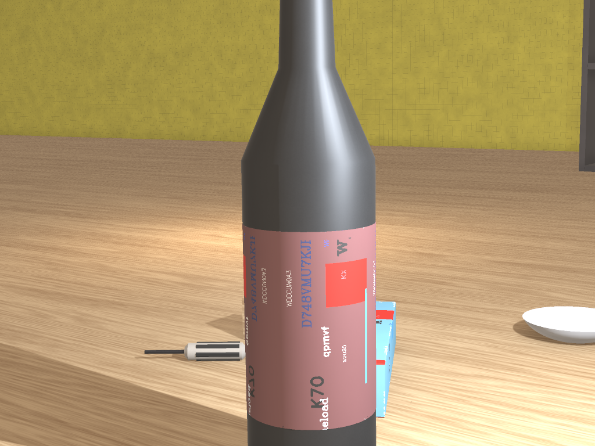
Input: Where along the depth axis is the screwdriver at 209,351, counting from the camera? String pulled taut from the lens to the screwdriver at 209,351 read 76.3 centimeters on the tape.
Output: 76.3 centimeters.
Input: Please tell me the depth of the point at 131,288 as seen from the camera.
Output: About 105.7 centimeters.
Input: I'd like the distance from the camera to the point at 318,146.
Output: About 48.4 centimeters.
